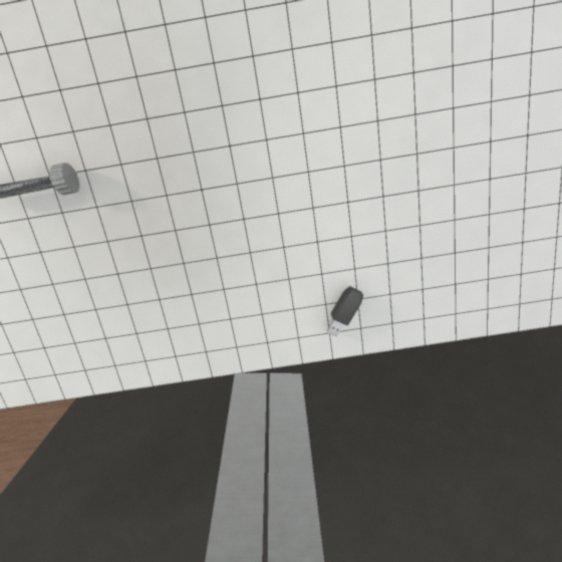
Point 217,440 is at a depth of 74 cm.
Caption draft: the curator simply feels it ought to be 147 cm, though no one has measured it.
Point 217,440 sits 74 cm from the camera.
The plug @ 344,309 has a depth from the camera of 28 cm.
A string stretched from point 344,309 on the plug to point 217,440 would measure 57 cm.
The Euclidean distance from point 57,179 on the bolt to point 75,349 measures 13 cm.
